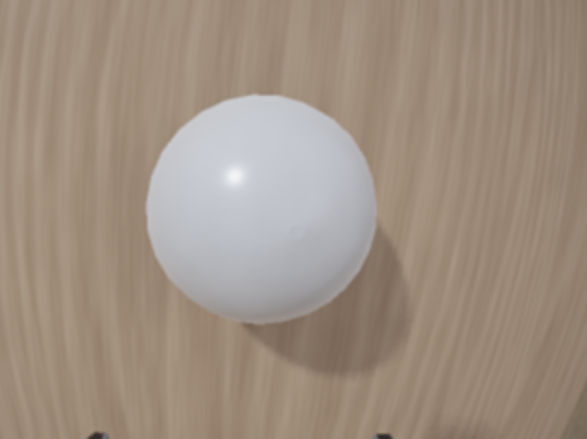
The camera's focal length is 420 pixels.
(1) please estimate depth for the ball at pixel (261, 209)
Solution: about 92 millimeters
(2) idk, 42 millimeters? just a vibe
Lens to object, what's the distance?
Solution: about 92 millimeters
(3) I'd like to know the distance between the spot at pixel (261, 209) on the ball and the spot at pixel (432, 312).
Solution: about 140 millimeters
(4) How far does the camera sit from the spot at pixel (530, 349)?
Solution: about 233 millimeters
